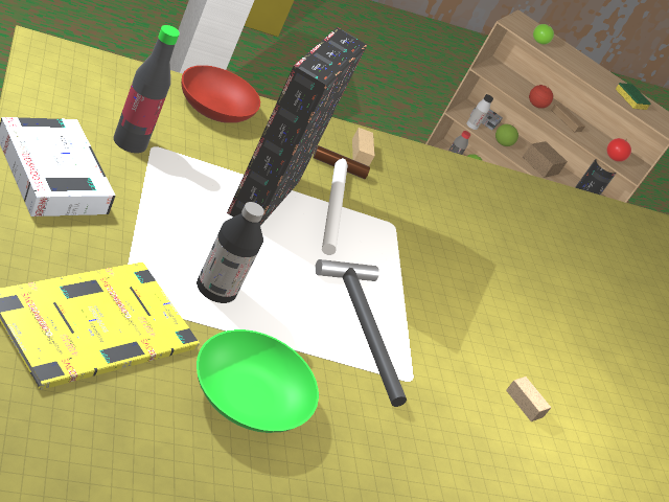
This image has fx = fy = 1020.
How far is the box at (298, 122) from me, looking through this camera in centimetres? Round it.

I'd say 160 cm.

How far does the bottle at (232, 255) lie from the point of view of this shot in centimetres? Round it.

It's about 151 cm away.

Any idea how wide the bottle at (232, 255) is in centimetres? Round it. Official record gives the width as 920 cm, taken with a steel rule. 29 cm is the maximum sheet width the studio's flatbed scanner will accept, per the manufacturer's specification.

About 6 cm, going by the photo. Is 920 cm a typo?

